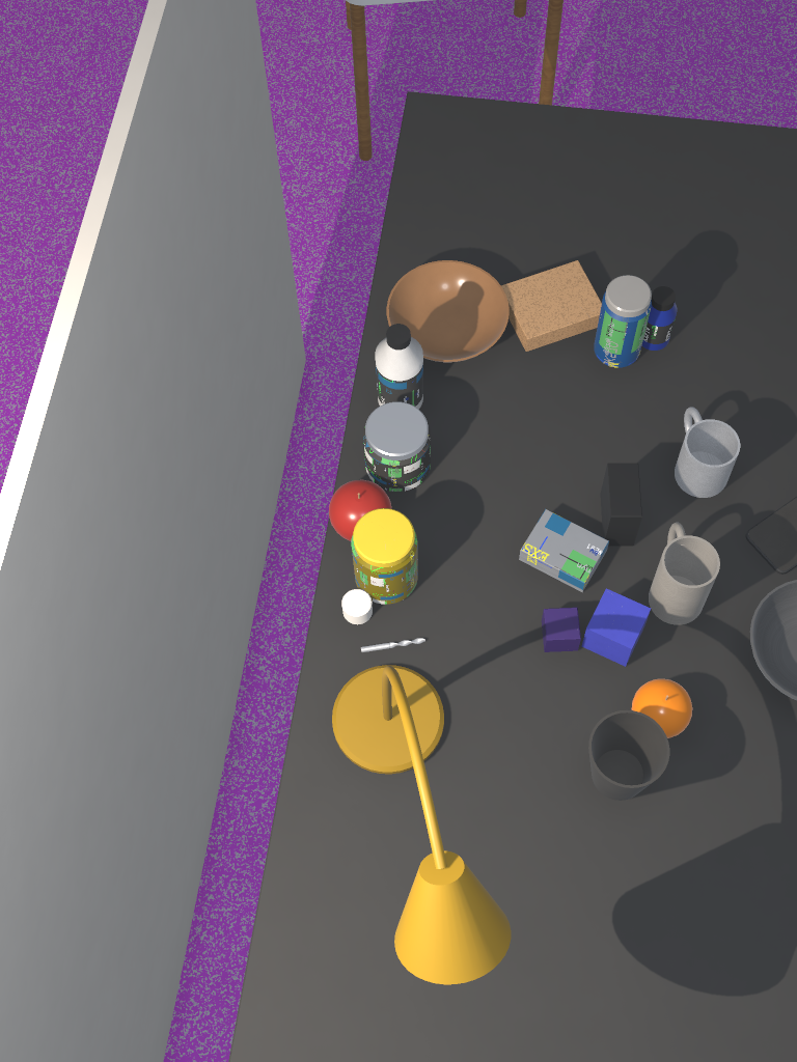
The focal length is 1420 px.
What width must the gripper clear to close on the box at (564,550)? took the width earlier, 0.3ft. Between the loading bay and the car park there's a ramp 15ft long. 0.3ft.
